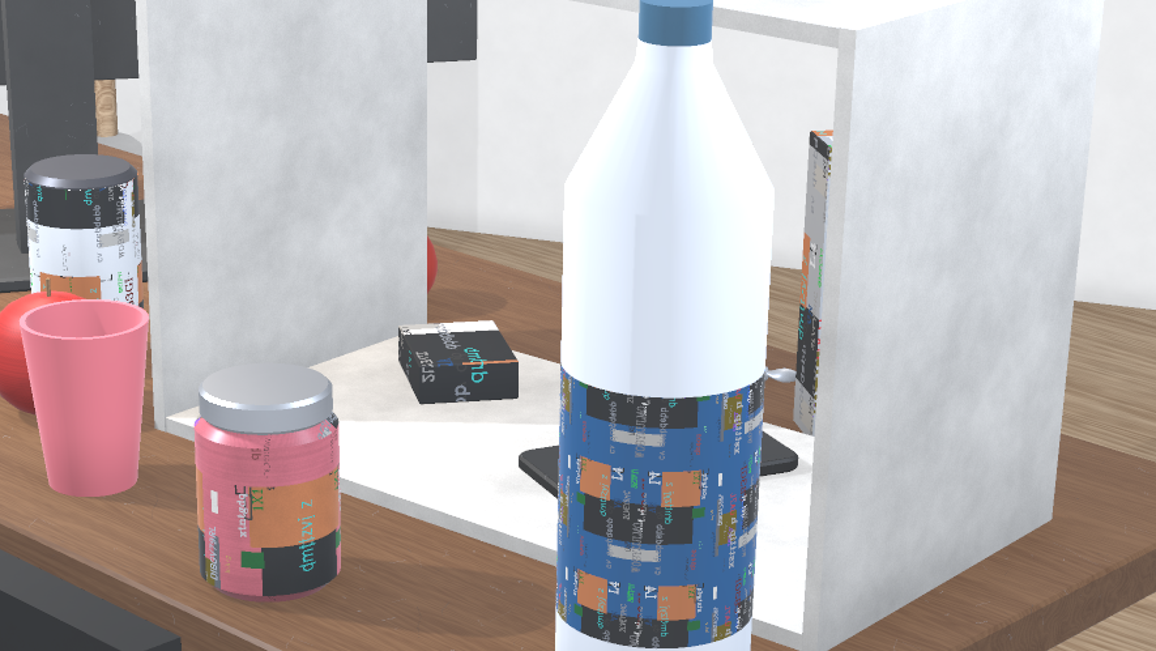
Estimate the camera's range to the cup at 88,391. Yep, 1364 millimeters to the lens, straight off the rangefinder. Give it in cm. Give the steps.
Distance from the camera ≈ 136.4 cm (your figure)
So the depth is 136.4 cm.
